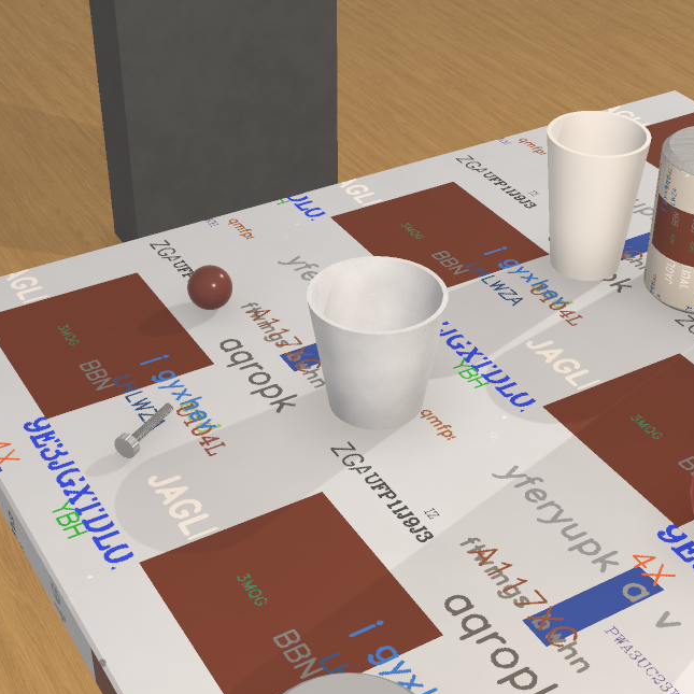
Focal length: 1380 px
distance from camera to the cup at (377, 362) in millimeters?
791 mm

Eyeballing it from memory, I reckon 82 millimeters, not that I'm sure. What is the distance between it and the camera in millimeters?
791 mm

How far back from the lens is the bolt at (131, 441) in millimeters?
803 mm

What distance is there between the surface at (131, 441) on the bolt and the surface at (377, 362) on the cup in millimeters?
149 mm

